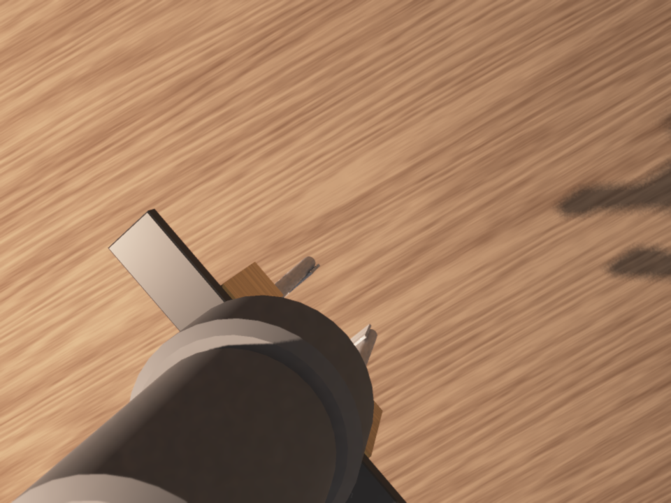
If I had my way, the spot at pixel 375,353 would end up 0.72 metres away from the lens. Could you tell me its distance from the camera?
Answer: approximately 0.567 metres
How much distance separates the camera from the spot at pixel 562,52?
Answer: approximately 0.557 metres
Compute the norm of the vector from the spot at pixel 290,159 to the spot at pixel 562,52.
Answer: approximately 0.223 metres
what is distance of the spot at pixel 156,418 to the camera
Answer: approximately 0.141 metres
